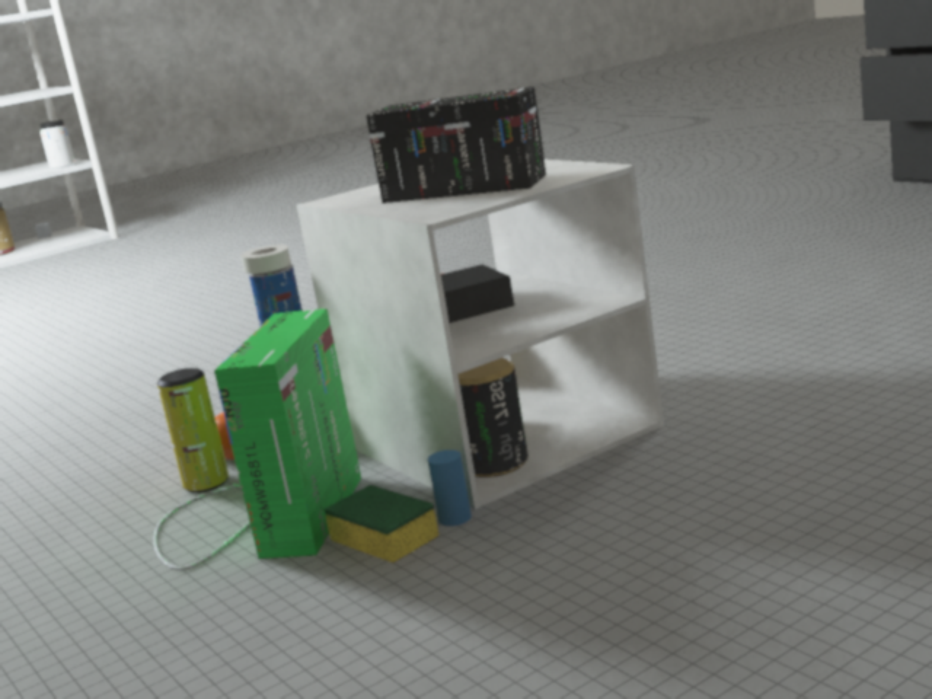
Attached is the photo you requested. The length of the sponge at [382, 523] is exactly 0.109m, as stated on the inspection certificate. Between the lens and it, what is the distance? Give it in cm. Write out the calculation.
True size = 10.9 cm (as stated)
Edge pixels: (327, 507), (433, 539)
Size in the image = sqrt((433 - 327)^2 + (539 - 507)^2) = 111 px
Focal length ≈ 1180 px
Depth = focal length * true size / size in the image = 1180 * 10.9 / 111 = 115.9 cm
